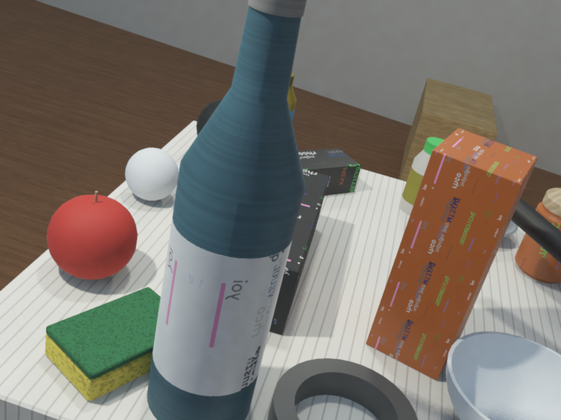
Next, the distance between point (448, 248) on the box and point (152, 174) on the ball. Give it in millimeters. 322 millimeters.
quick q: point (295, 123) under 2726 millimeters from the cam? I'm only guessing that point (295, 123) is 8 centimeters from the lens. Nope.
